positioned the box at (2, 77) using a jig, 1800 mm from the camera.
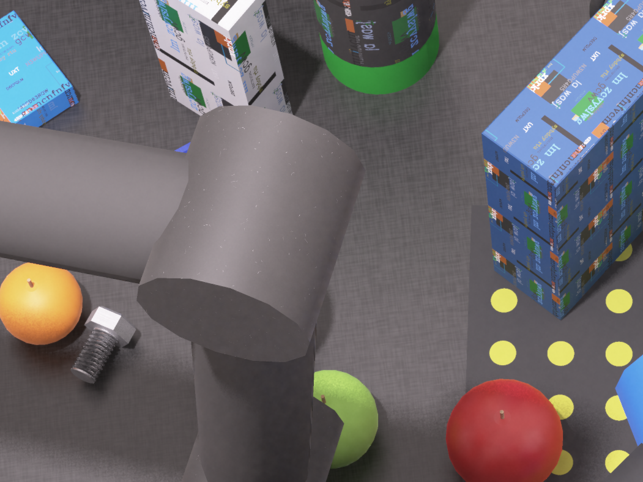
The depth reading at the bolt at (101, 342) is 1696 mm.
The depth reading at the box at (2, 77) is 1800 mm.
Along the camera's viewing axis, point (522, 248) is 1635 mm out.
